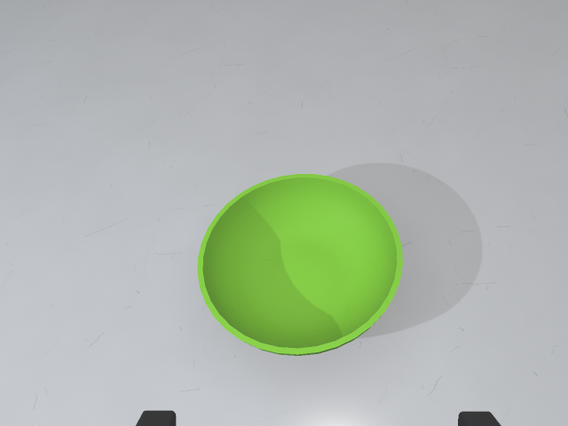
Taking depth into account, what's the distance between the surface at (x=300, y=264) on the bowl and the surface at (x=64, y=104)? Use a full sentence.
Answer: The direct distance between the surface at (x=300, y=264) on the bowl and the surface at (x=64, y=104) works out to 26.8 cm.
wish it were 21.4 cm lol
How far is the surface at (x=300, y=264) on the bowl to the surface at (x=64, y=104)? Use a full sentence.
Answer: The vector from the surface at (x=300, y=264) on the bowl to the surface at (x=64, y=104) has a length of 26.8 cm.
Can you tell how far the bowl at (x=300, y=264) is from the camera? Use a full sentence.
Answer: The camera sees the bowl at (x=300, y=264) at a depth of 28.4 cm.
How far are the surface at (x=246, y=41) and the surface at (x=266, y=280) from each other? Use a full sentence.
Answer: Taking depth into account, the surface at (x=246, y=41) and the surface at (x=266, y=280) are 24.9 cm apart.
